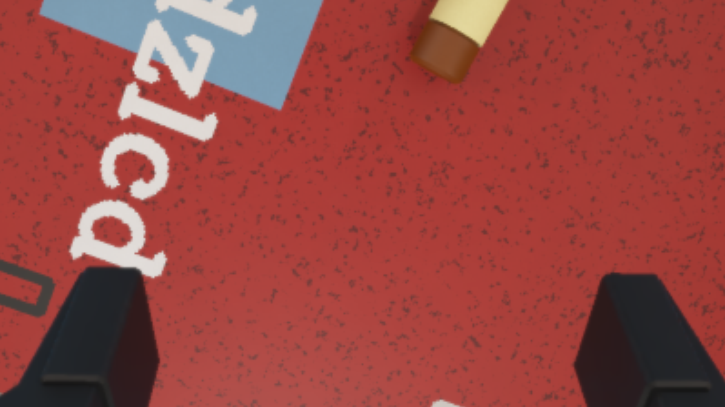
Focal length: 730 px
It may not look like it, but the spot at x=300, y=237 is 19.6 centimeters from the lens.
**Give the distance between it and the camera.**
Based on your figure, 19.6 centimeters.

